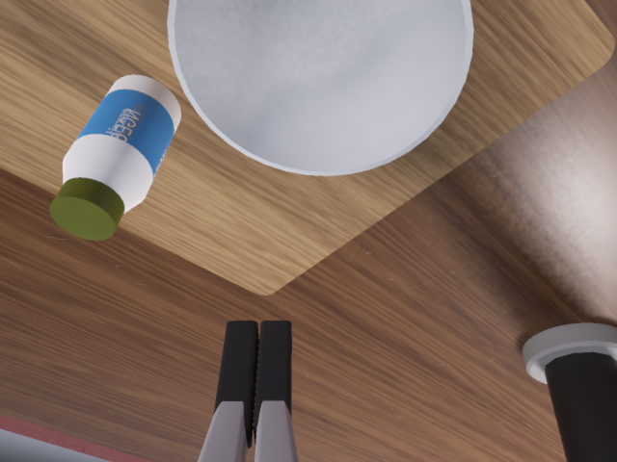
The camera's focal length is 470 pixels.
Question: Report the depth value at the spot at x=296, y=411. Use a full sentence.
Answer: The camera is separated from the spot at x=296, y=411 by 63 centimetres.

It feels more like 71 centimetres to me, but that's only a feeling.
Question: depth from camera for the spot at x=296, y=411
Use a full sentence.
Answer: The z-distance from the camera to the spot at x=296, y=411 is 63 centimetres.

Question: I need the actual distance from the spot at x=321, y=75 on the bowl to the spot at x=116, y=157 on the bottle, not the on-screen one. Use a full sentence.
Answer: The straight-line distance between the spot at x=321, y=75 on the bowl and the spot at x=116, y=157 on the bottle is 11.3 centimetres.

